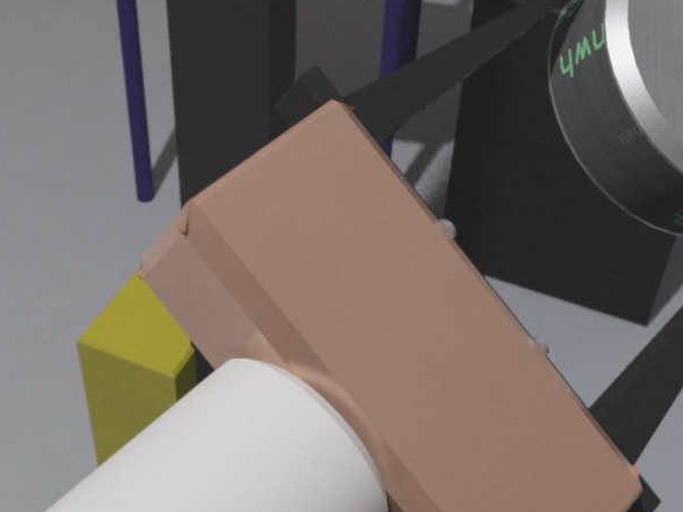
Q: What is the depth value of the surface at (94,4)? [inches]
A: About 87.7 inches from the camera.
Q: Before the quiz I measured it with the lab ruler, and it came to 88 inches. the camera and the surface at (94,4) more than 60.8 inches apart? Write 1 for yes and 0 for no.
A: 1
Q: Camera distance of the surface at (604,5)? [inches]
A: 11.6 inches from the camera.
